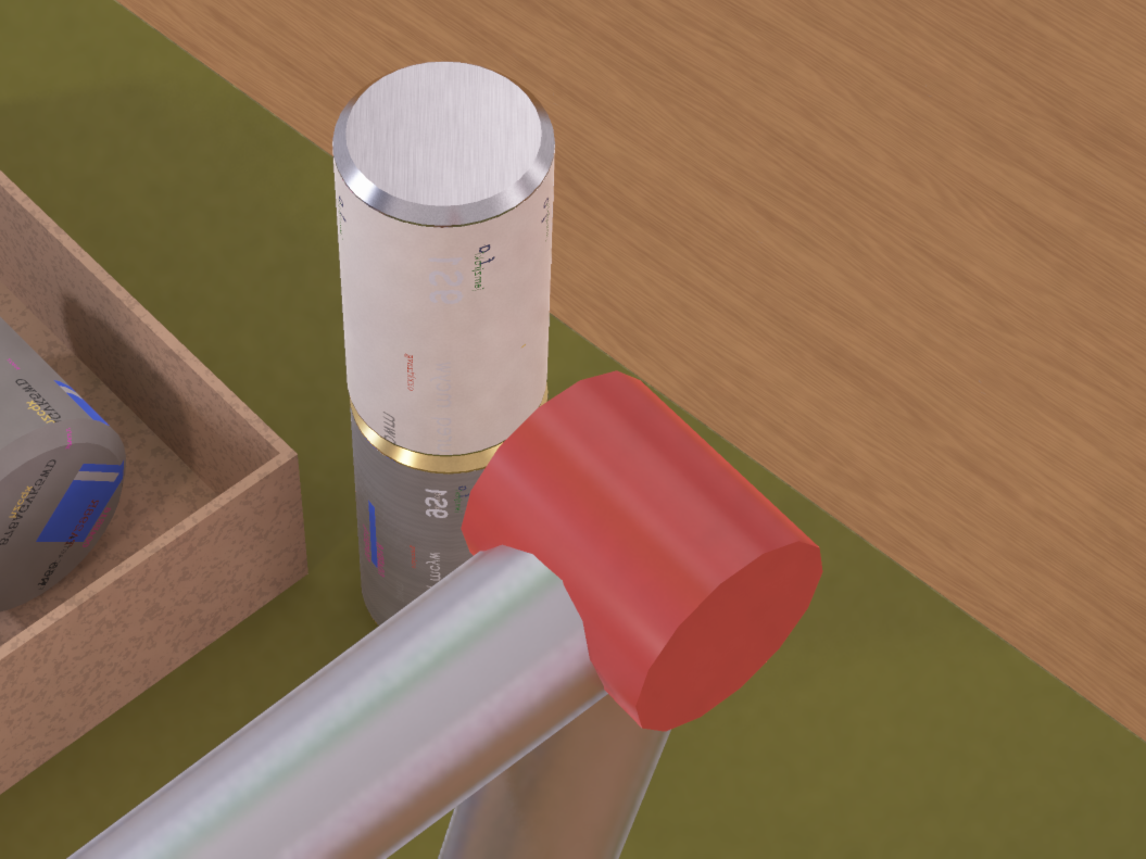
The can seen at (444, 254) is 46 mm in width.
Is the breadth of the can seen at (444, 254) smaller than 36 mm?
no
